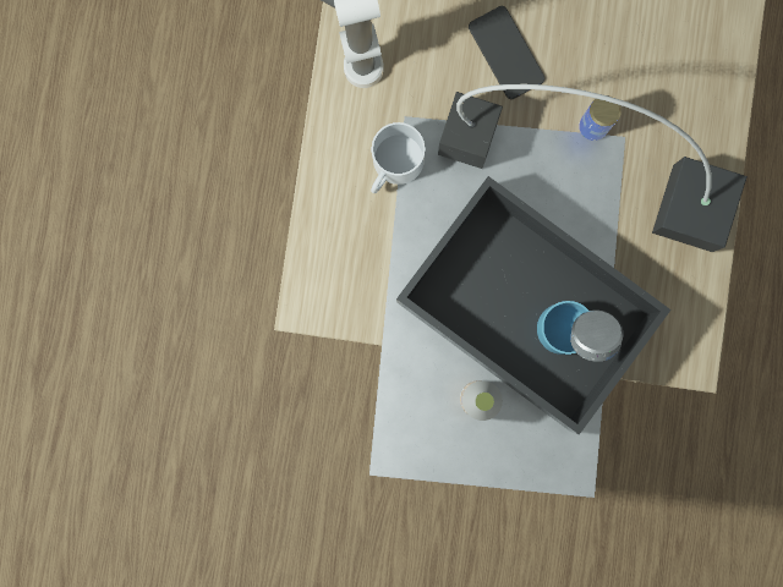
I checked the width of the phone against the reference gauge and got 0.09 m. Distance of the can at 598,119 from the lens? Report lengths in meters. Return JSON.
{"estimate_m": 2.27}
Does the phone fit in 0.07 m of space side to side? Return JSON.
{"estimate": false}
